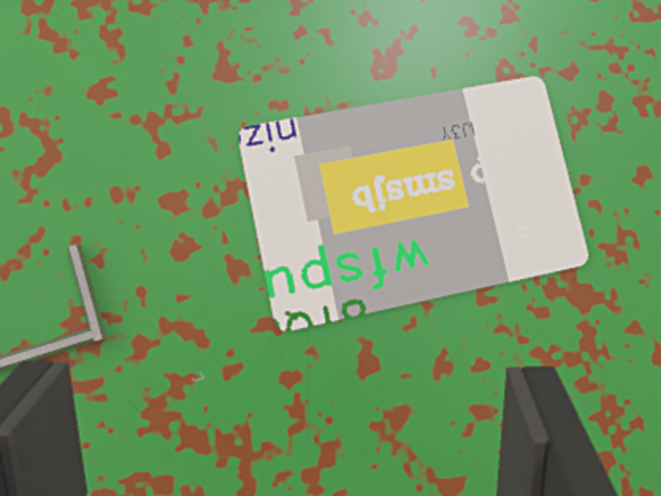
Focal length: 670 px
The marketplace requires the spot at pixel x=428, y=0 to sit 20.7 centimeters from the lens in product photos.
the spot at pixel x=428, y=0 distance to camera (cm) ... 18.3
